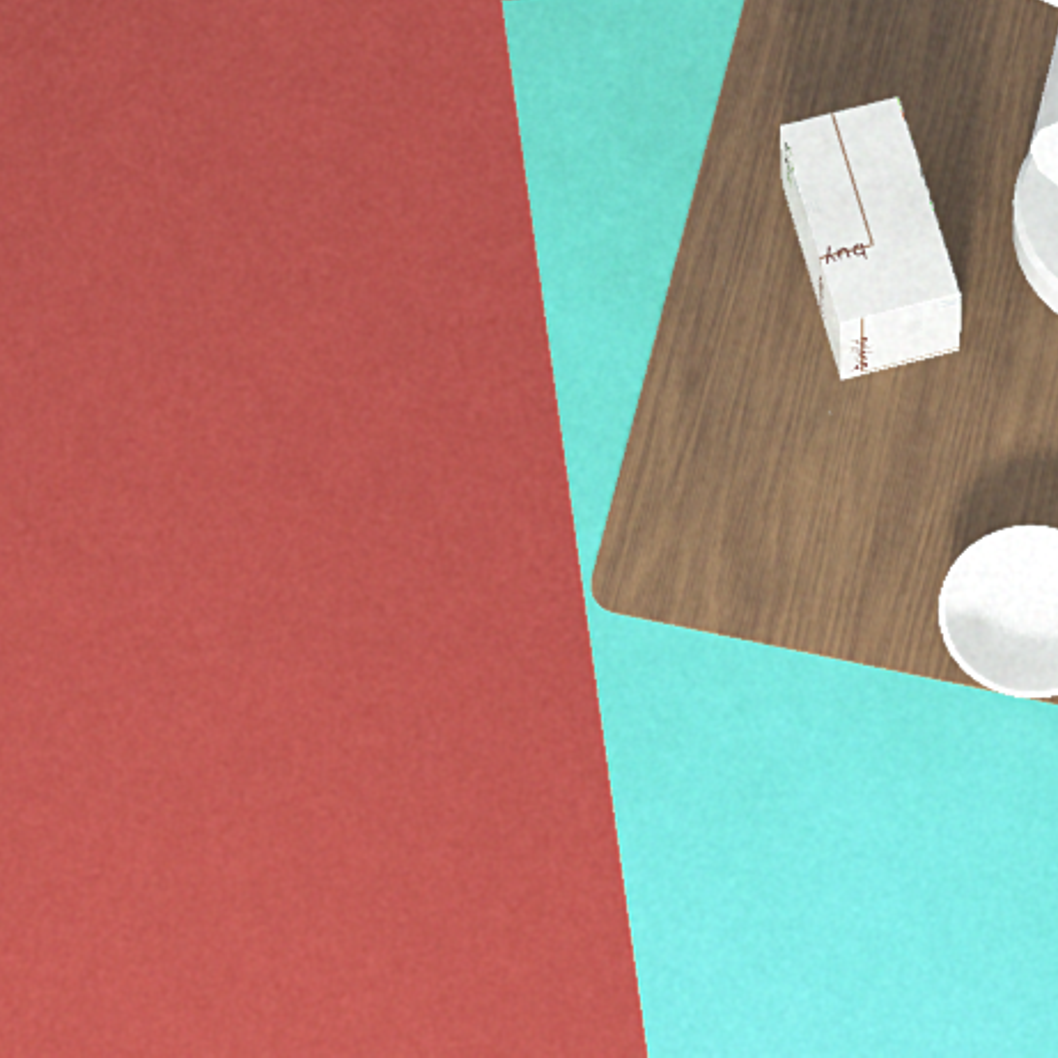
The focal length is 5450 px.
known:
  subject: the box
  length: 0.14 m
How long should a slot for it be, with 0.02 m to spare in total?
Going by the figure you gave, it's 0.16 m.
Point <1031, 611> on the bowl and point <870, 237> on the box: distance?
I get 0.22 m.
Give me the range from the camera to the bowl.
2.89 m from the camera.
